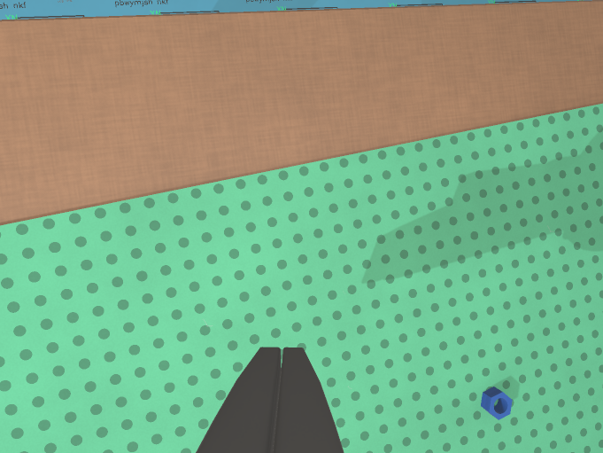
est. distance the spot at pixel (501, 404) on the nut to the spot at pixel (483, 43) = 0.197 m
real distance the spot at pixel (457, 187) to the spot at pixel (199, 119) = 0.137 m
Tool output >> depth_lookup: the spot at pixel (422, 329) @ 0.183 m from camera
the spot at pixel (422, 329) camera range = 0.183 m
